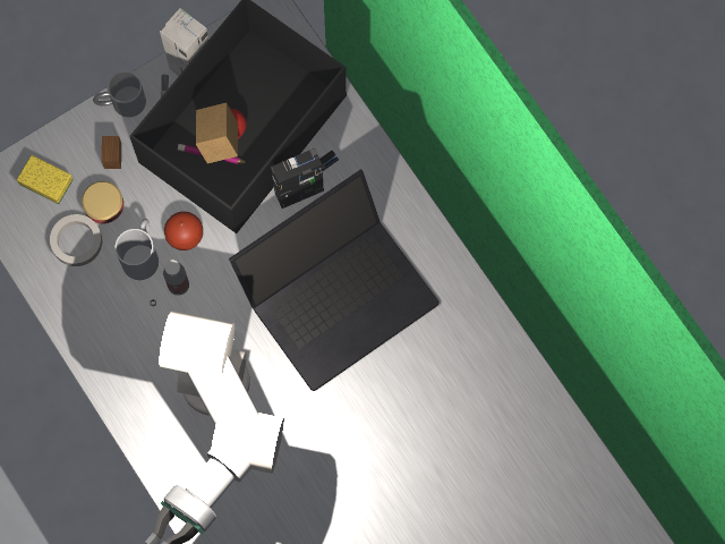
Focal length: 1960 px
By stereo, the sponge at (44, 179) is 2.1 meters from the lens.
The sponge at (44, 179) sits 2.1 meters from the camera.
